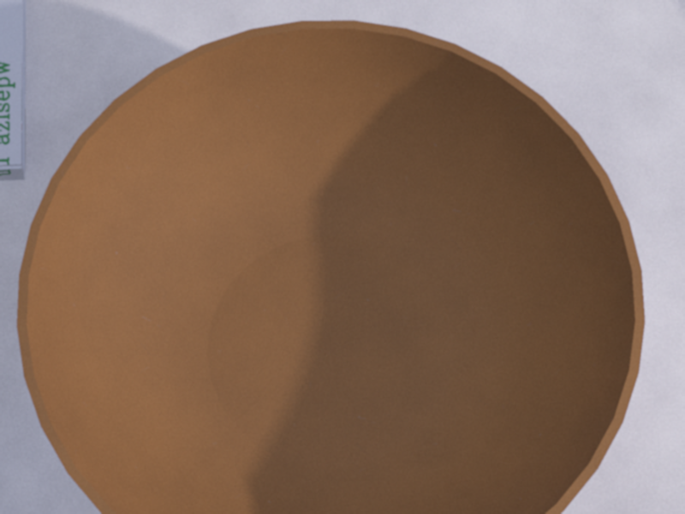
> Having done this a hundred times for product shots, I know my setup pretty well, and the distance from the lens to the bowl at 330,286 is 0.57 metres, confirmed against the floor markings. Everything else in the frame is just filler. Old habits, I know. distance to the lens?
0.57 metres
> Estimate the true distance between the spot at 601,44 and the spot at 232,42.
about 0.104 metres
